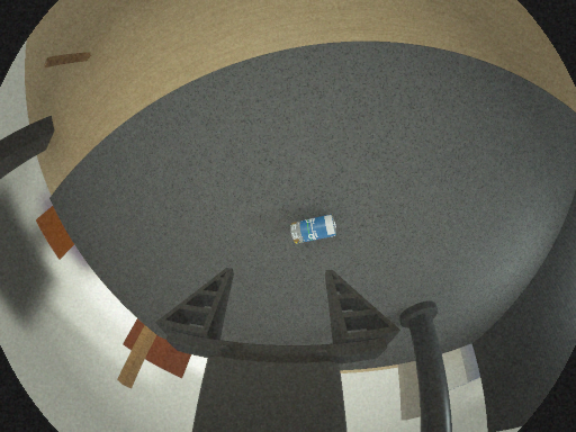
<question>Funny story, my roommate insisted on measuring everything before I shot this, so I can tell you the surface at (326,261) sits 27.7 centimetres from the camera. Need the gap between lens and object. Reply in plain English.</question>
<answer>The surface at (326,261) has a depth from the camera of 27.7 centimetres.</answer>
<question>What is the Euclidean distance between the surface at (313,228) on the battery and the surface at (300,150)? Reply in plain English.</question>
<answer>The vector from the surface at (313,228) on the battery to the surface at (300,150) has a length of 8.8 centimetres.</answer>
